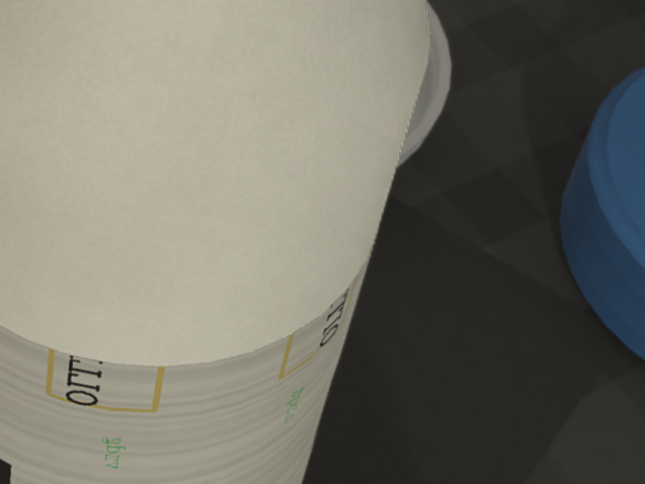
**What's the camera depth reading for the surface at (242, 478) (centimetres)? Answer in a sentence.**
The surface at (242, 478) has a depth from the camera of 27.3 centimeters.

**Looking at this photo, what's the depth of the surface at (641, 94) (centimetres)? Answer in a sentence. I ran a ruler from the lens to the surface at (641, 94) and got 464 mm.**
Measured from the camera, the surface at (641, 94) is 46.4 centimeters away.

